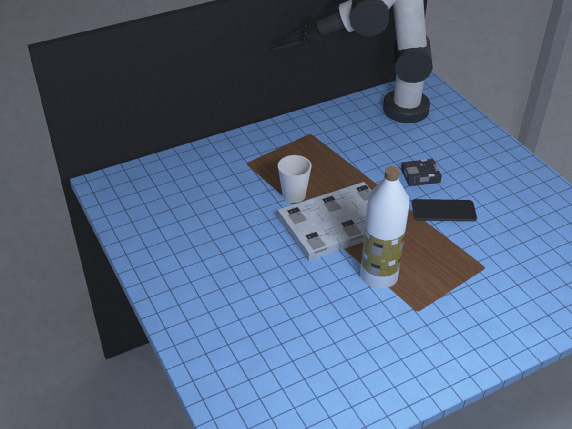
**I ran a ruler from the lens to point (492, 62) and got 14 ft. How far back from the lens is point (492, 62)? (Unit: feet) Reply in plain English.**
Depth: 14 ft.

